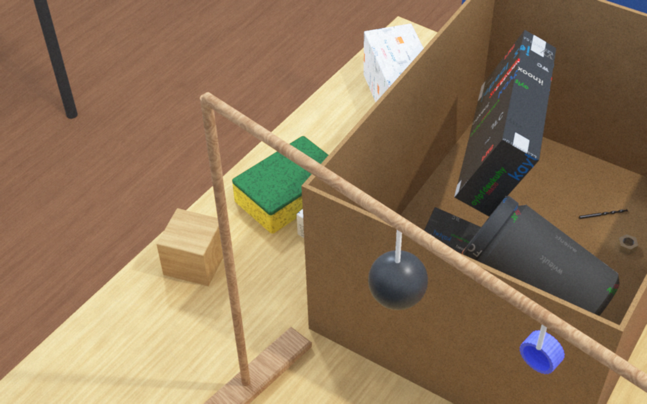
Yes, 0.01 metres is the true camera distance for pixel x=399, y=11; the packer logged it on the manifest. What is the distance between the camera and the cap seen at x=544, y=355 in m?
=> 0.612 metres
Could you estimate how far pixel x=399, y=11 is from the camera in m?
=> Roughly 2.71 metres. The 0.01 metres figure must have the wrong number or unit.
